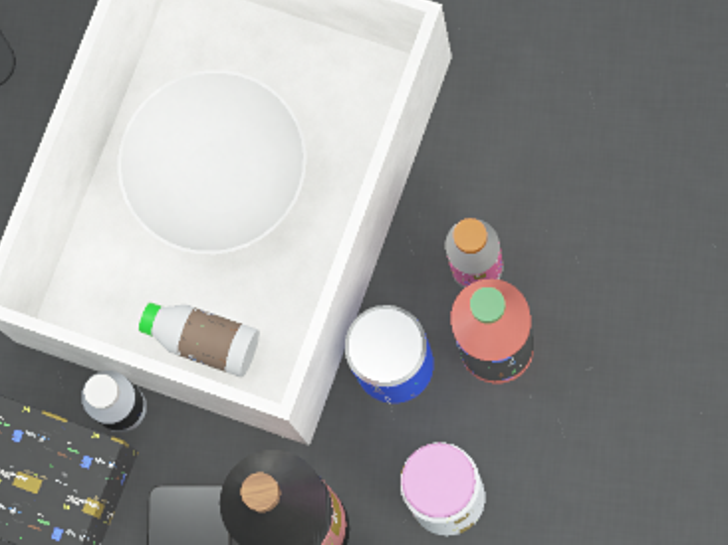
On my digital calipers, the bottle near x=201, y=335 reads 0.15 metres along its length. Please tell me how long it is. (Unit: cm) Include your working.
Actual size = 15.0 cm (as stated)
So the length is 15.0 cm.
